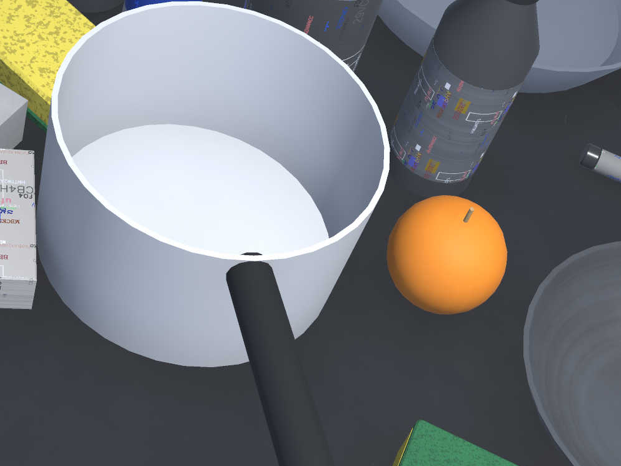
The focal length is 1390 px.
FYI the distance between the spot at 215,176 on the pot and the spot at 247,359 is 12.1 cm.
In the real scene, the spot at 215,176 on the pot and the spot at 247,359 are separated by 12.1 cm, point to point.
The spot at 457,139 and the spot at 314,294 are 14.4 cm apart.
